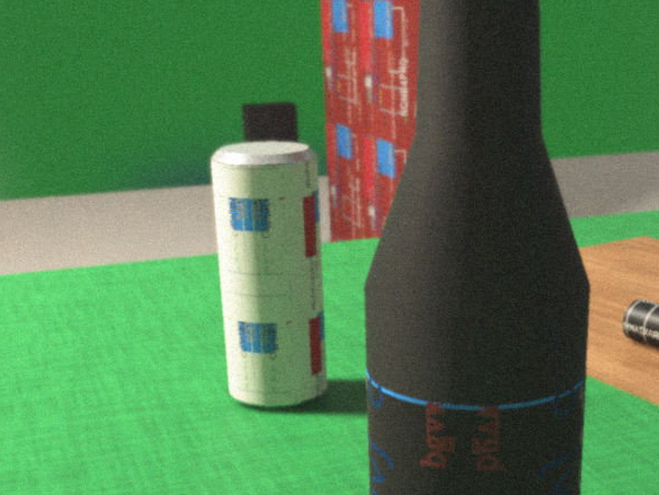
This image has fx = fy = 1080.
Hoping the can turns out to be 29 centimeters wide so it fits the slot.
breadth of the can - 5.2 centimeters
